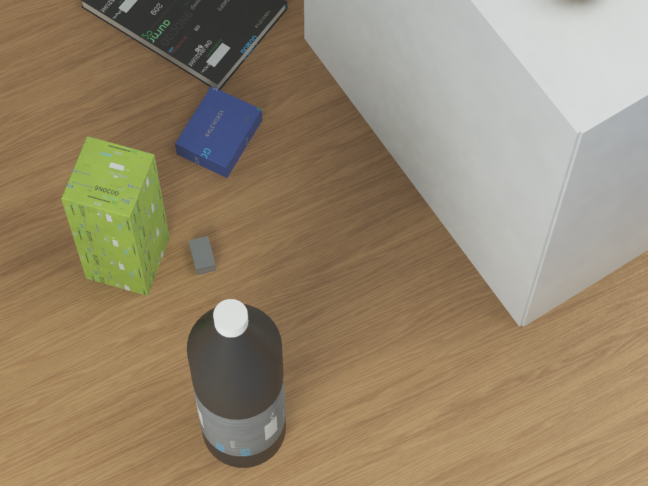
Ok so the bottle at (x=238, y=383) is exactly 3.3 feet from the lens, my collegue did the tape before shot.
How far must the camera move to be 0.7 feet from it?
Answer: 2.6 feet
